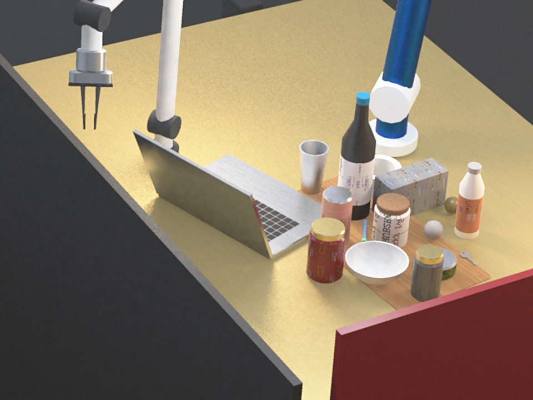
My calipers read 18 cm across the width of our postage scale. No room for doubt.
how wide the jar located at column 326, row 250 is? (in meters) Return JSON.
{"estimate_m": 0.08}
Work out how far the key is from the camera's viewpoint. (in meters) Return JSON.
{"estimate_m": 5.12}
